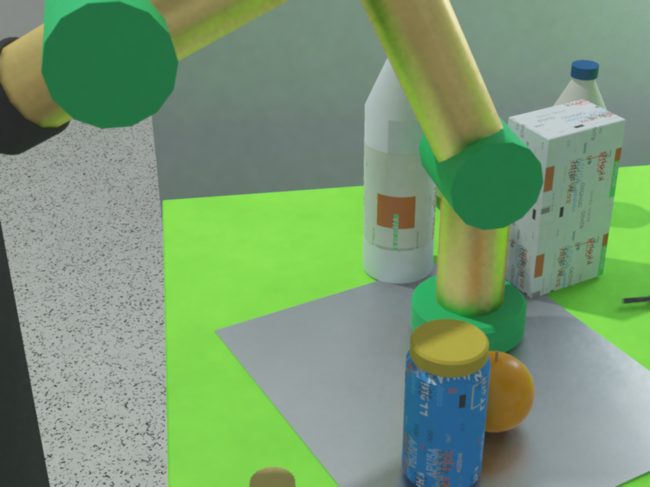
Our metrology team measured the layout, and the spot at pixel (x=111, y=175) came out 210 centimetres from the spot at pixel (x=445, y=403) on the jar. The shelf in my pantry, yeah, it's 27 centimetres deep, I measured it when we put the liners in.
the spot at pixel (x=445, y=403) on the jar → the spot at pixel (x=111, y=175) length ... 210 centimetres
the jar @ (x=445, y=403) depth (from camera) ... 64.8 centimetres
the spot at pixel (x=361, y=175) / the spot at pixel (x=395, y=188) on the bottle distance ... 39.5 centimetres
